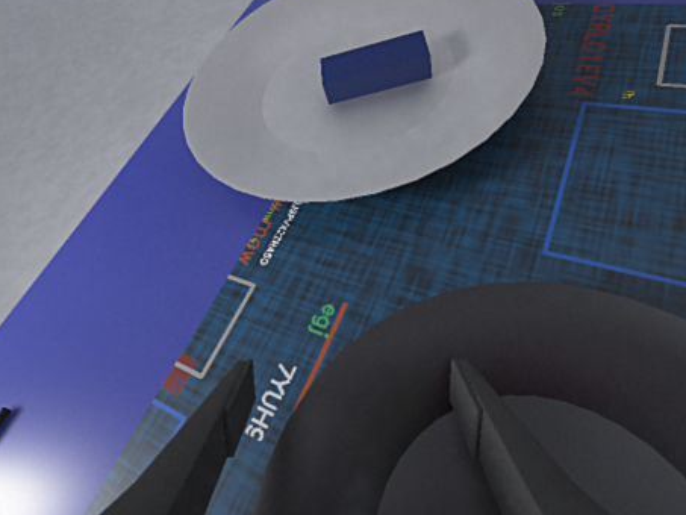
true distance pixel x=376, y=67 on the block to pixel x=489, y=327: 166 millimeters
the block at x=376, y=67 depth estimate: 236 millimeters
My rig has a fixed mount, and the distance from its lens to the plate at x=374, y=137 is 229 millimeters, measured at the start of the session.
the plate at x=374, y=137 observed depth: 229 millimeters
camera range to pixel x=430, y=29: 265 millimeters
